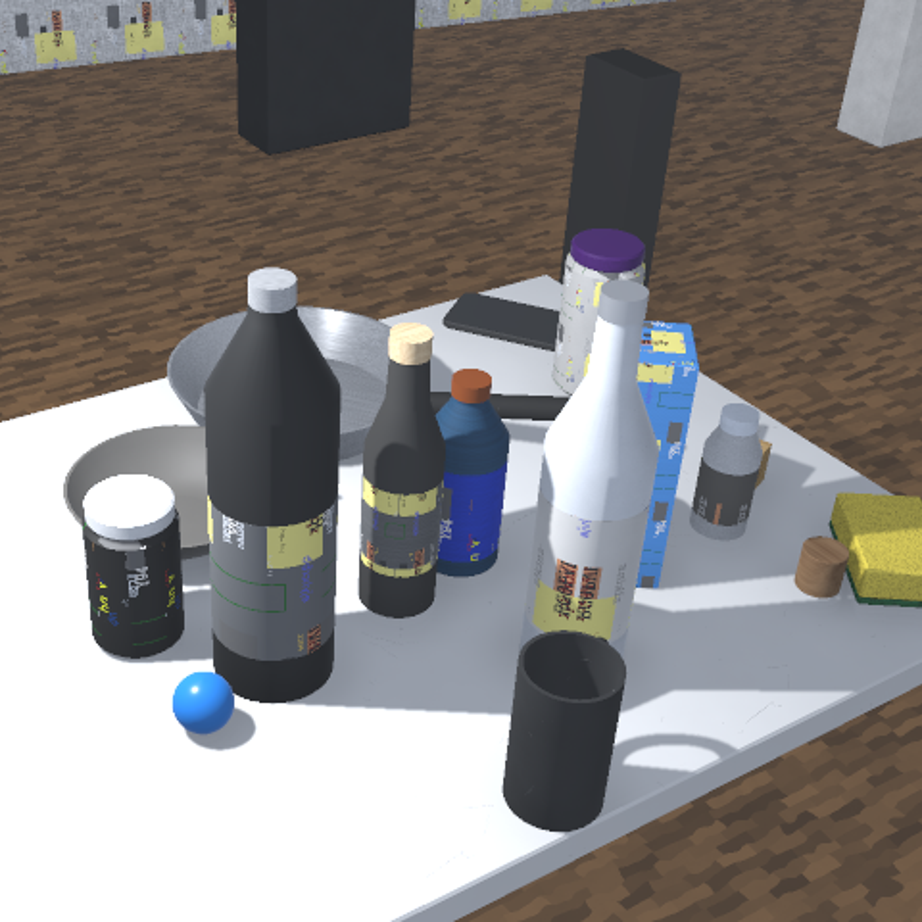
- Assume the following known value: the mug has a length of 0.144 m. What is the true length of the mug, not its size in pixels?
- 0.144 m
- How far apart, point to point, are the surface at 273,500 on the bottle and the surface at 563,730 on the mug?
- 0.262 m
